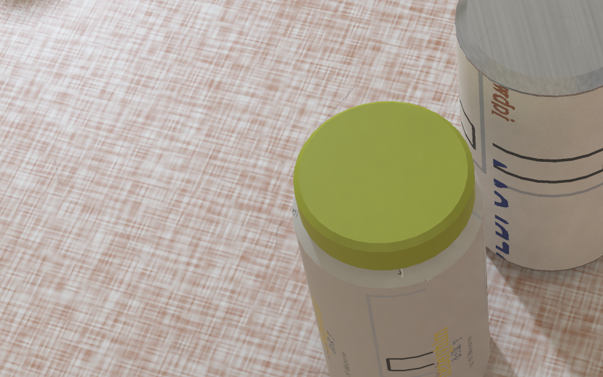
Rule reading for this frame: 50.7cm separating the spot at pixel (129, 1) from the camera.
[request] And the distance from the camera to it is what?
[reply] 50.7cm
